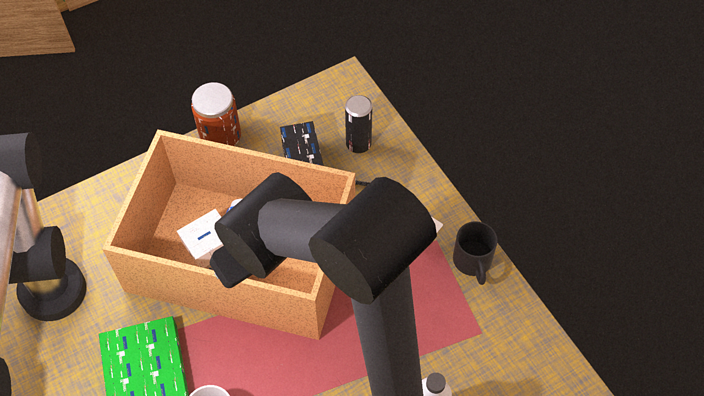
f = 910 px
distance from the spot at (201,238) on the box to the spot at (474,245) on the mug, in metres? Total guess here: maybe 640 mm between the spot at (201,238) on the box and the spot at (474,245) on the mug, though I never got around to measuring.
0.52 m
